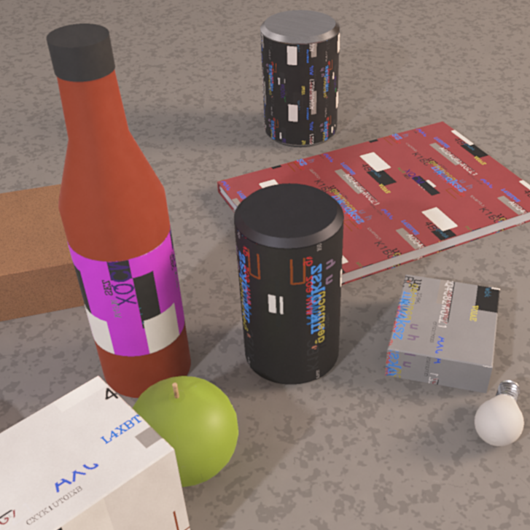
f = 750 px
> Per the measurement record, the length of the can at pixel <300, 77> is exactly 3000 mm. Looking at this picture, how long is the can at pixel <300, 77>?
It looks closer to 125 mm, so I'd double-check that 3000 mm.
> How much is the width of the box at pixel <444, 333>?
68 mm
